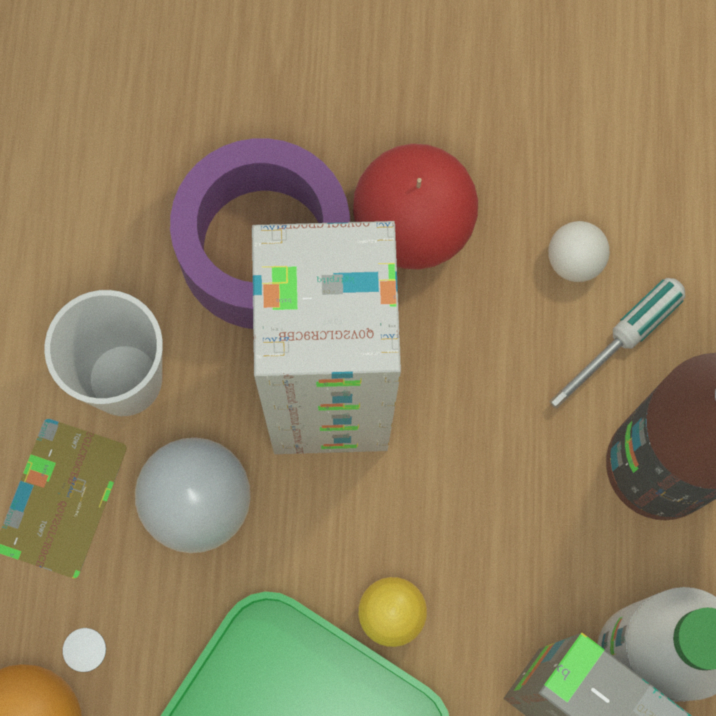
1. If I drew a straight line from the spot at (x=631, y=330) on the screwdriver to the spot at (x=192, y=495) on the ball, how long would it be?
28.6 centimeters.
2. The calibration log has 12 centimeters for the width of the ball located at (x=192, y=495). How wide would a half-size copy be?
6 centimeters.
